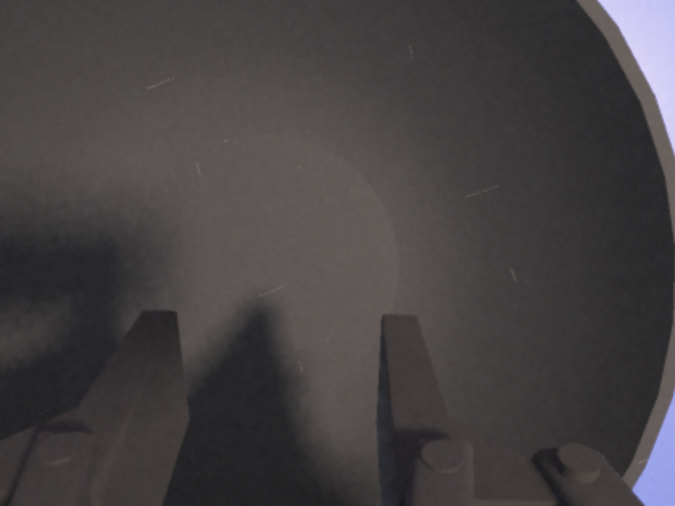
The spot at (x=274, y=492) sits 0.171 m from the camera.
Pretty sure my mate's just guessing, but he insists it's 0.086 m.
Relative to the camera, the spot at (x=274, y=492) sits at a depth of 0.171 m.
